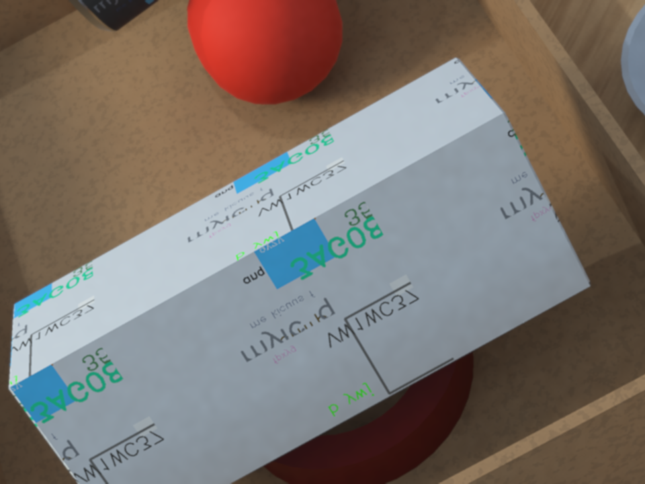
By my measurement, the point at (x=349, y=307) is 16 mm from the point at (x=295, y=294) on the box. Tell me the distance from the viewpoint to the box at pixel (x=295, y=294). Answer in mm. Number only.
433
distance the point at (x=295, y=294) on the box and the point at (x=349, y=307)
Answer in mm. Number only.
16
